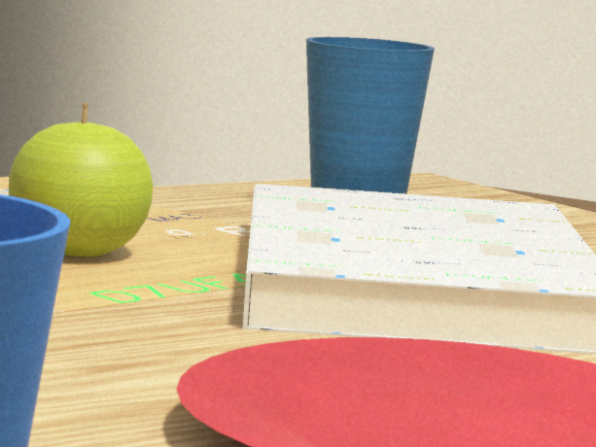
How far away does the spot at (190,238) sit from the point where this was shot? Around 1.05 metres.
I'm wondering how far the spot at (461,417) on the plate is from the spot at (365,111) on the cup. Around 0.388 metres.
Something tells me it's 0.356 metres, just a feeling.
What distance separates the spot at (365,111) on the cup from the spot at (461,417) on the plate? Around 0.388 metres.
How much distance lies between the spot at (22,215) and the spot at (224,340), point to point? Around 0.311 metres.
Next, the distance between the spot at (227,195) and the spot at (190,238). Around 0.149 metres.
